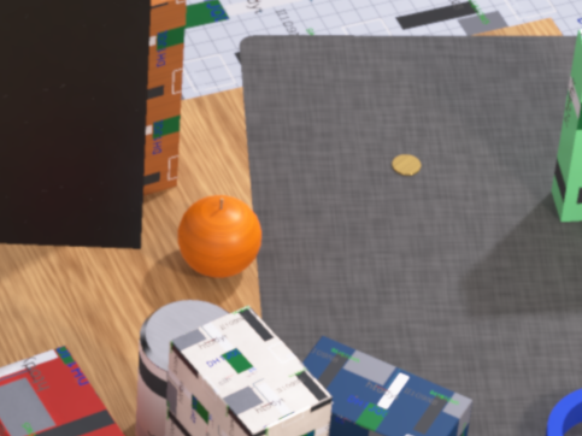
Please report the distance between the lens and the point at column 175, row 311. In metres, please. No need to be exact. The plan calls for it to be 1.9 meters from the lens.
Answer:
2.2
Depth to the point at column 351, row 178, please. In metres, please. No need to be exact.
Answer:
2.5
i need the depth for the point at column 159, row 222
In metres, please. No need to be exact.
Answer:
2.4
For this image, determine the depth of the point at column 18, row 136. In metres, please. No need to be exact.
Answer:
2.2
